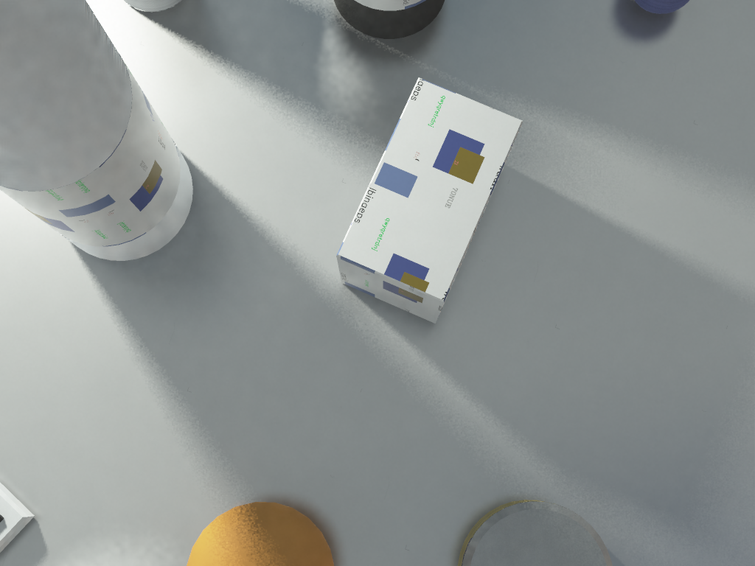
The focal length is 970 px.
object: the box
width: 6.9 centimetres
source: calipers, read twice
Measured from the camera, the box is 58 centimetres away.
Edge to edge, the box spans 6.9 centimetres.
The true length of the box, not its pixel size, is 14 centimetres.
